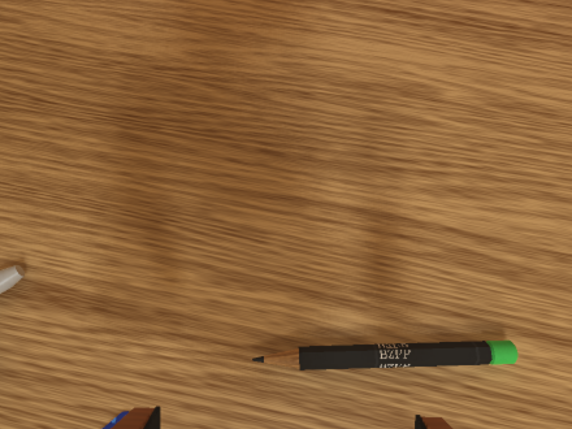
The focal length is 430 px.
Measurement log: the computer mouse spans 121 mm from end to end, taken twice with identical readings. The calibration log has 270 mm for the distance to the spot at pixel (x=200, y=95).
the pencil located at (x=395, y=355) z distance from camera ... 215 mm.
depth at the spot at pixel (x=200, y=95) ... 270 mm.
